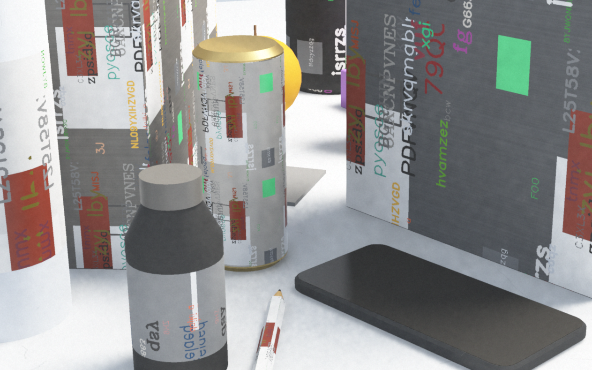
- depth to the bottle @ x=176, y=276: 52.9 centimeters
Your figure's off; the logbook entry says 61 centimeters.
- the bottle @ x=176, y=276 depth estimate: 61 centimeters
